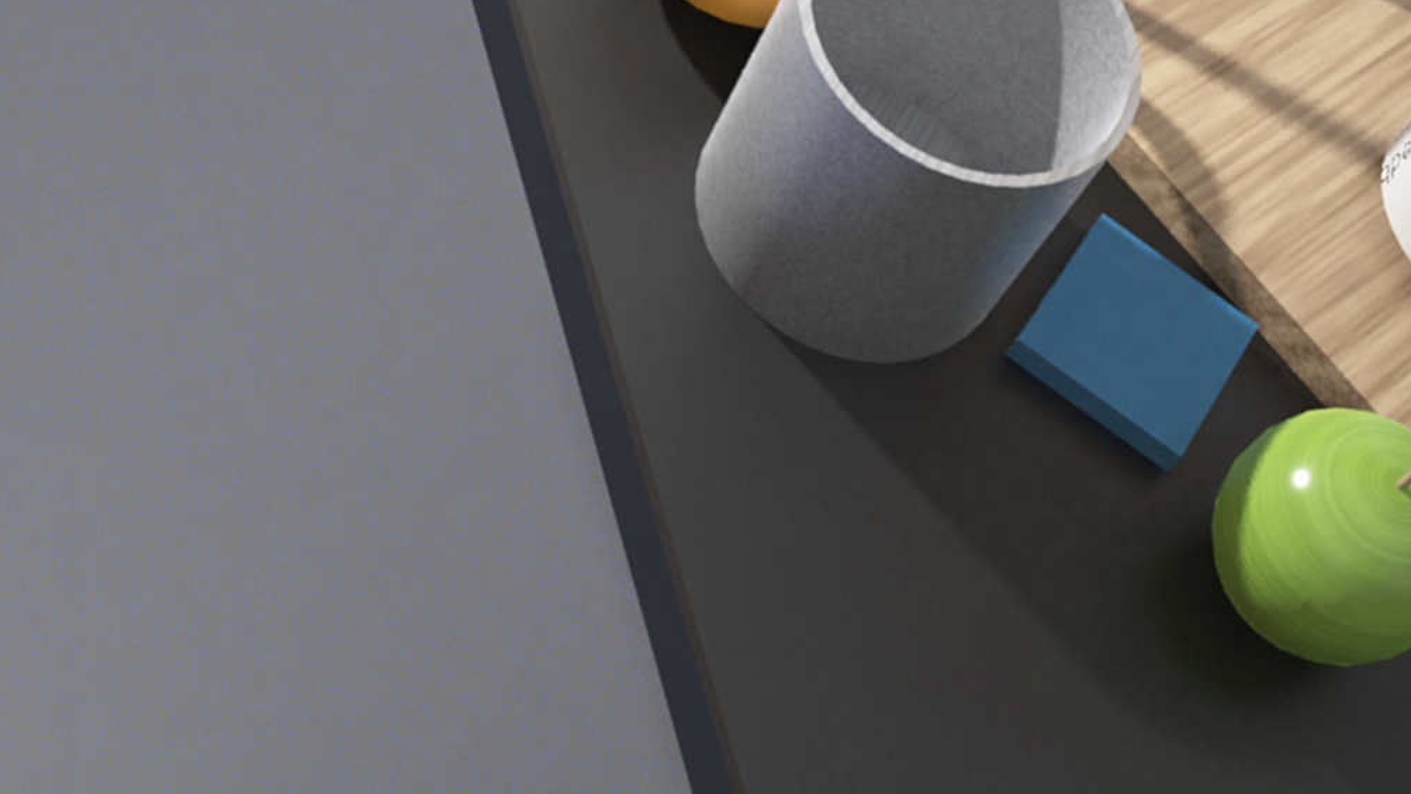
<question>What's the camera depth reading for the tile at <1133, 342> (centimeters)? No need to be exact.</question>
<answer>~65 cm</answer>
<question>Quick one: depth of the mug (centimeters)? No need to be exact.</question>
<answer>~66 cm</answer>
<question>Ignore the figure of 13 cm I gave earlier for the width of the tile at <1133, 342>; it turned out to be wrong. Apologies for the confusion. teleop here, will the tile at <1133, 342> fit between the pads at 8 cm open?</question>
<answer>yes</answer>
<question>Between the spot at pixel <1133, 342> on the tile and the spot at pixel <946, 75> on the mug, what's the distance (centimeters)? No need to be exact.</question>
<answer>~9 cm</answer>
